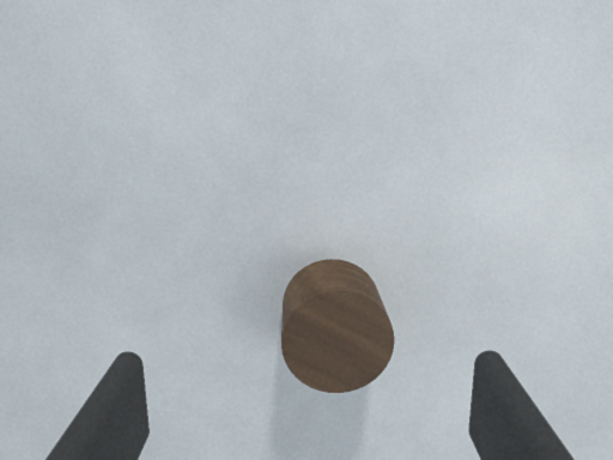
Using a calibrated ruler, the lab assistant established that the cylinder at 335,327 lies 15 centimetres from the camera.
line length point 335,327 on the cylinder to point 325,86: 7 centimetres
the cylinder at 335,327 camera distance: 15 centimetres
